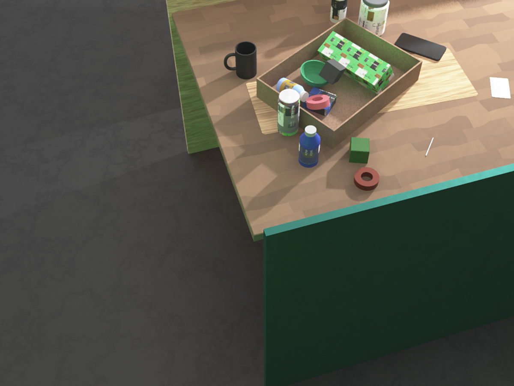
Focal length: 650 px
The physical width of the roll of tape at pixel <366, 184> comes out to 0.2 feet.
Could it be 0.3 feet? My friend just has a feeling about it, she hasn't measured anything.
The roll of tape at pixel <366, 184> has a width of 0.2 feet.
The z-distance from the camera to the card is 6.5 feet.
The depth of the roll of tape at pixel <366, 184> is 5.7 feet.
